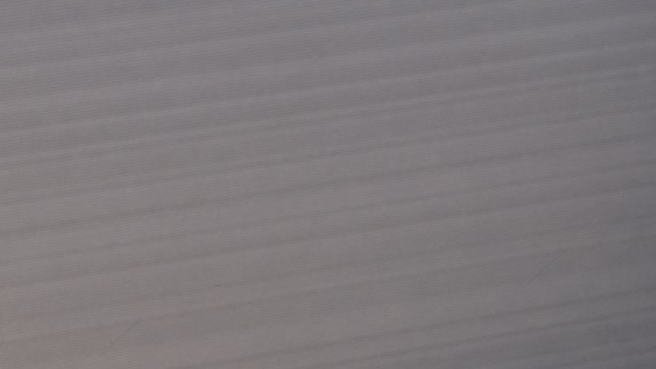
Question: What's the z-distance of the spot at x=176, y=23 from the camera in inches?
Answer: 15.9 in

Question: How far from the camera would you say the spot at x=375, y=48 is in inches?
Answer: 16.4 in

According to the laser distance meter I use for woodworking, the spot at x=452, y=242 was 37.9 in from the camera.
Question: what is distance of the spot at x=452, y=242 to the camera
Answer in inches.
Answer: 37.9 in

